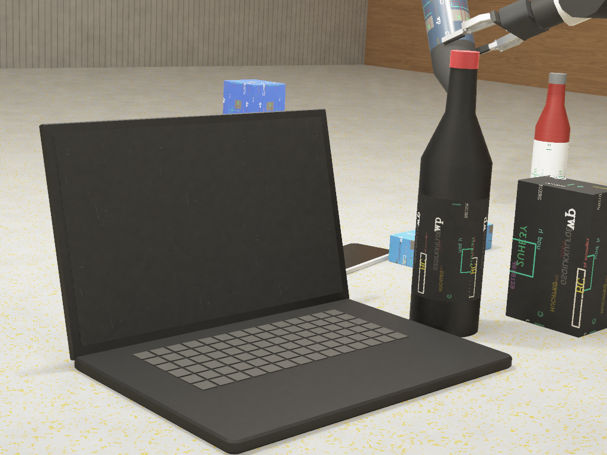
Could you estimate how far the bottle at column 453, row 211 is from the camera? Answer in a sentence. Relative to the camera, the bottle at column 453, row 211 sits at a depth of 1.138 metres.
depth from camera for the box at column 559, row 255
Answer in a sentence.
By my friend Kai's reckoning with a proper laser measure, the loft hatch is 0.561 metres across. Along the camera's viewing axis, the box at column 559, row 255 is 1.194 metres out.
